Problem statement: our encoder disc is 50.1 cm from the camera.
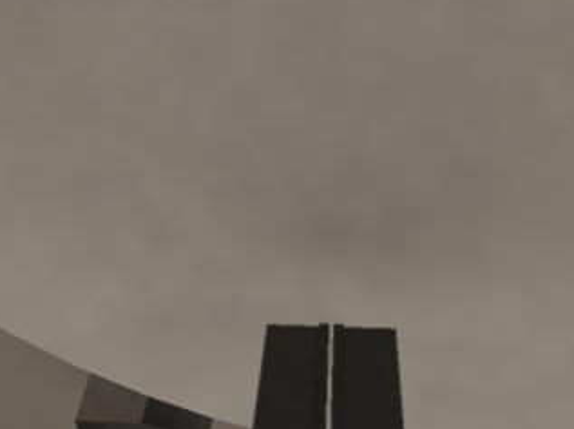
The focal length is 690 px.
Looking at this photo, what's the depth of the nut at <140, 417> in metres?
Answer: 0.192
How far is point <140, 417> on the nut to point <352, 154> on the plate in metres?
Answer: 0.117
